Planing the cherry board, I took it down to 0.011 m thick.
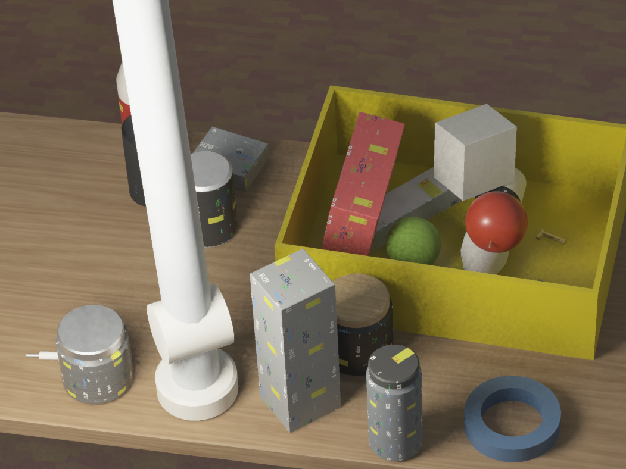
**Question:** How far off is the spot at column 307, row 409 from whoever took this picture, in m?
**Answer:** approximately 2.96 m

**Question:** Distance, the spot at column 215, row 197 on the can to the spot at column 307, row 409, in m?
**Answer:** approximately 0.33 m

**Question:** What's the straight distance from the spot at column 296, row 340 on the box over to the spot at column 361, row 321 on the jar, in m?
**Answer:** approximately 0.12 m

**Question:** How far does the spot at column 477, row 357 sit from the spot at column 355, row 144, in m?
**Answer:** approximately 0.31 m

